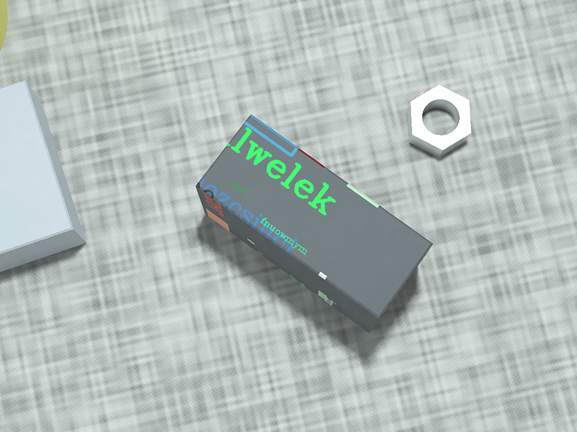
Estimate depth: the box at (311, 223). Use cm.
Roughly 47 cm
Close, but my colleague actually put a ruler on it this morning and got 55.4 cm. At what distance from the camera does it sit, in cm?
55.4 cm
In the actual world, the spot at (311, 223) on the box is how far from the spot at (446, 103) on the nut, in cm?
Roughly 11.8 cm
